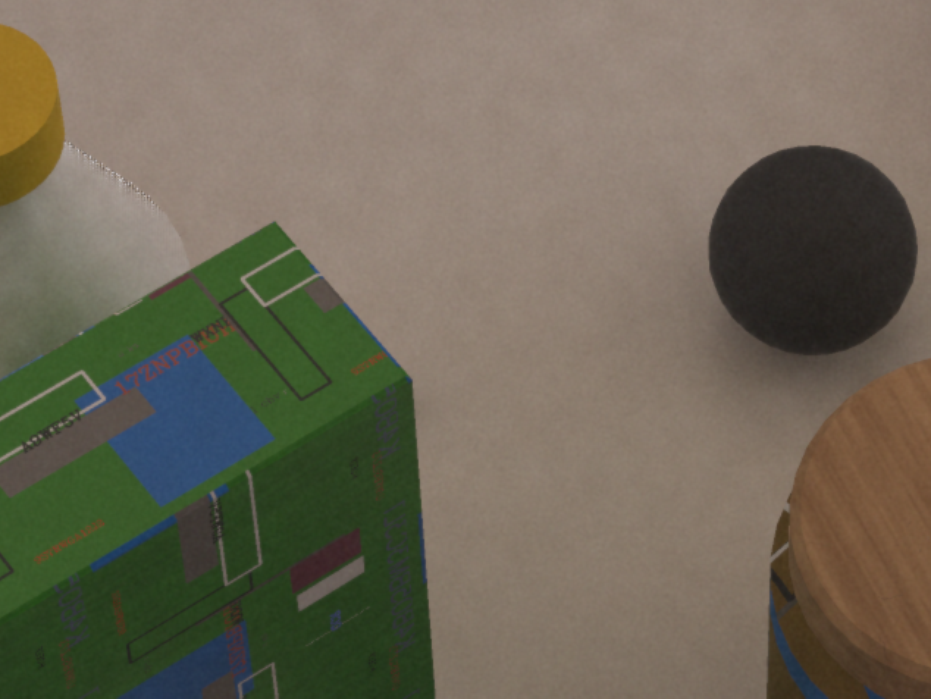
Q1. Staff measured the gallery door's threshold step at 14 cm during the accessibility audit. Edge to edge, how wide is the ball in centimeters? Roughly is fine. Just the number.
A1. 4

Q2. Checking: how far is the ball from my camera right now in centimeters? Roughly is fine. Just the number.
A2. 99

